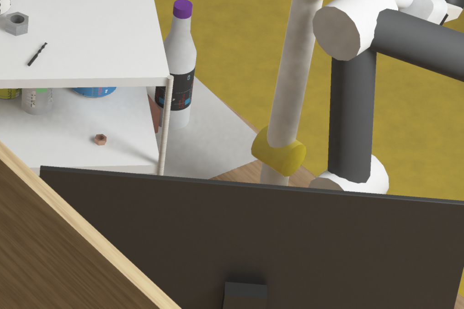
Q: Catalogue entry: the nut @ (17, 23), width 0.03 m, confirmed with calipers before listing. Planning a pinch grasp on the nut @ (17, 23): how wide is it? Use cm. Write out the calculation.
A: True size ≈ 3.0 cm (from the question)
Answer: 3.0 cm
